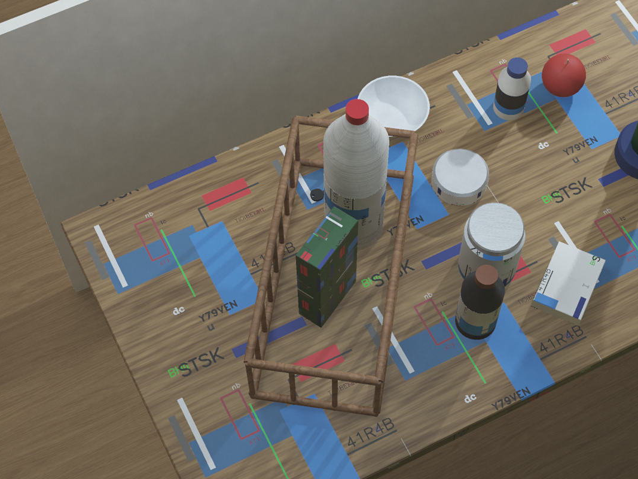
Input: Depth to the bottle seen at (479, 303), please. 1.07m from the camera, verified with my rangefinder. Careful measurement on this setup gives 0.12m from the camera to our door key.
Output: 1.07m
